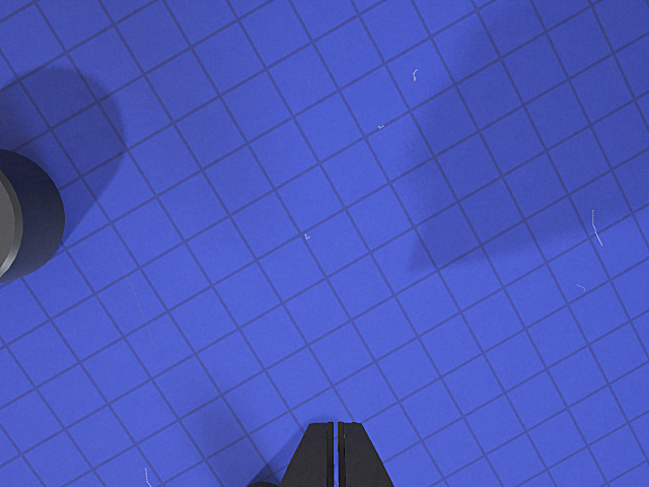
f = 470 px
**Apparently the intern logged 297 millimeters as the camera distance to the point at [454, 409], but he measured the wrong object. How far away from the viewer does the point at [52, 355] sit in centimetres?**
15.7 cm

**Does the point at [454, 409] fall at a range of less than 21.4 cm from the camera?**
Yep

